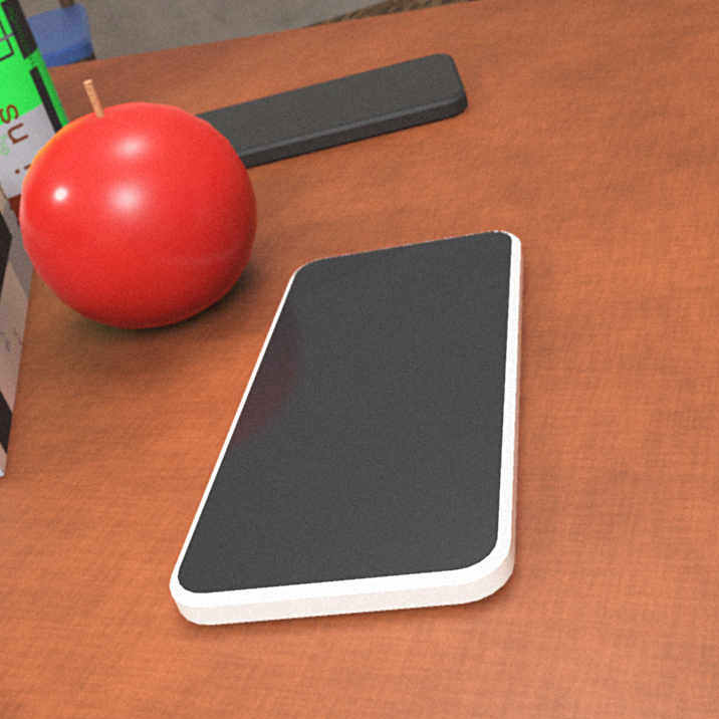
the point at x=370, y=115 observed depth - 43 cm
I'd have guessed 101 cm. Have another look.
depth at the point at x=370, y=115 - 43 cm
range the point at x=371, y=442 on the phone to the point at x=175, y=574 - 5 cm
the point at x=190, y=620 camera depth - 21 cm
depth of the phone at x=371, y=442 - 24 cm
